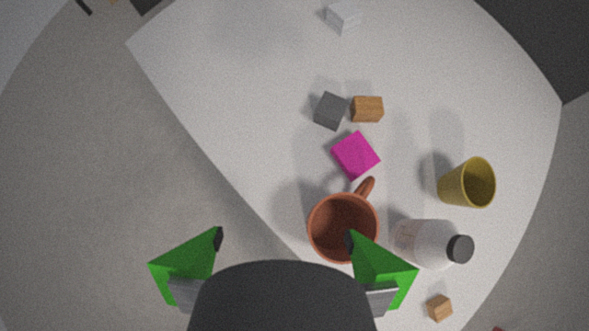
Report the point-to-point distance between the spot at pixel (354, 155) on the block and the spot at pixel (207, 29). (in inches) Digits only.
15.3
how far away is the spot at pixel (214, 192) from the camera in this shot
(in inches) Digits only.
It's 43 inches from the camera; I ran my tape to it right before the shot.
43
